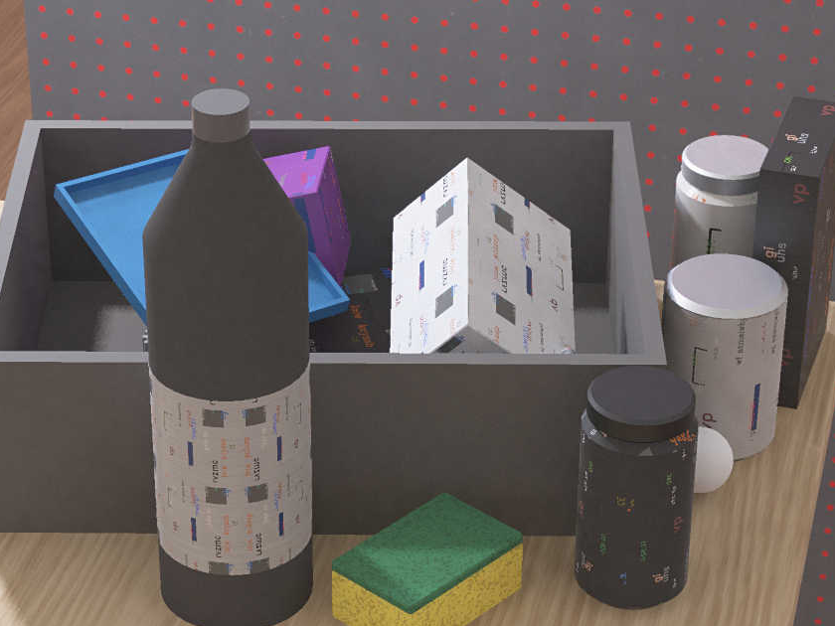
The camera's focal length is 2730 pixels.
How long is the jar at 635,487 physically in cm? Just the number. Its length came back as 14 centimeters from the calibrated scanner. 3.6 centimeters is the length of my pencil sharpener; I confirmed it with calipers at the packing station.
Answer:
14
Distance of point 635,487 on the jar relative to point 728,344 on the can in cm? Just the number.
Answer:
17
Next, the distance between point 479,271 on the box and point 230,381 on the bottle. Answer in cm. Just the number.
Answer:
23
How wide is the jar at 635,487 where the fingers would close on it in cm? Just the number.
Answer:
6
